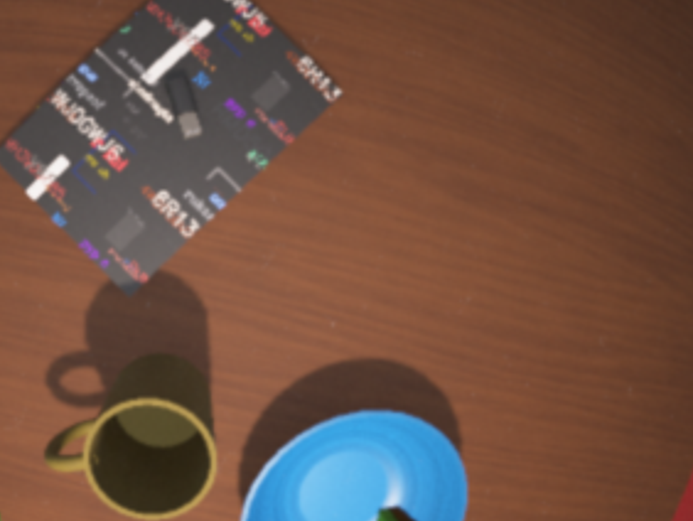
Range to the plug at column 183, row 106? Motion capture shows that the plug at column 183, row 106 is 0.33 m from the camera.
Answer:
0.33 m
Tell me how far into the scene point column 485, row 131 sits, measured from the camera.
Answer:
about 0.41 m
